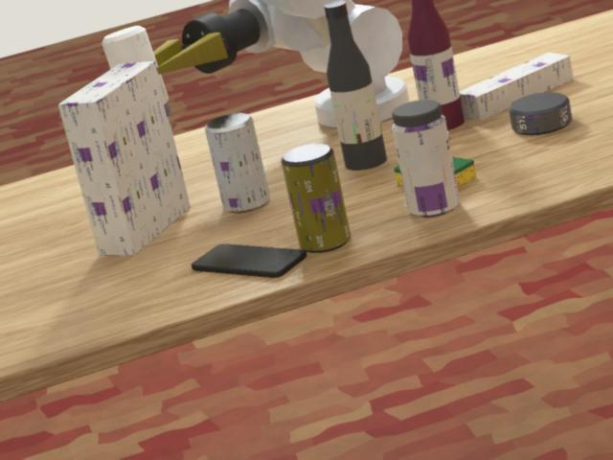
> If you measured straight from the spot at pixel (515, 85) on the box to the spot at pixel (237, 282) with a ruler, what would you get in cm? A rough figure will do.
Looks like 62 centimetres.
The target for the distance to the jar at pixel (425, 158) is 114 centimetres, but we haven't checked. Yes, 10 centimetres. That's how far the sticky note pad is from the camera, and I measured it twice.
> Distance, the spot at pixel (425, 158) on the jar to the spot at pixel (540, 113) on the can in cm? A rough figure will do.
29 centimetres or so.
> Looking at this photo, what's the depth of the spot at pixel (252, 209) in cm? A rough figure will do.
220 centimetres from the camera.
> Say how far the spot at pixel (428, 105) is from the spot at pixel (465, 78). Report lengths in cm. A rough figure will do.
I get 55 centimetres.
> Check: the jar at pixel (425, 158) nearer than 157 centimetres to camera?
No
